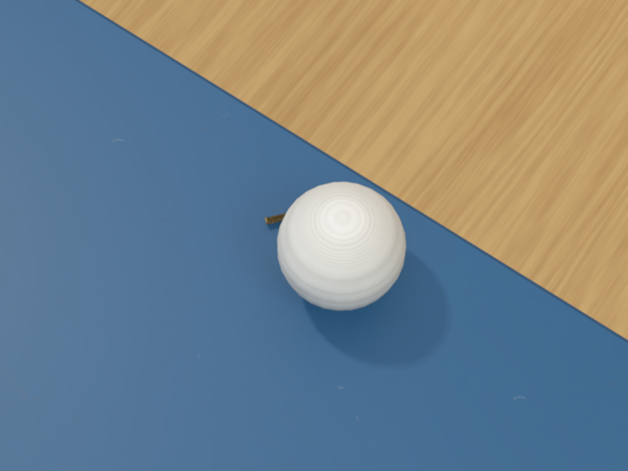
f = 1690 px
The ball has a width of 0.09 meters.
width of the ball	0.09 meters
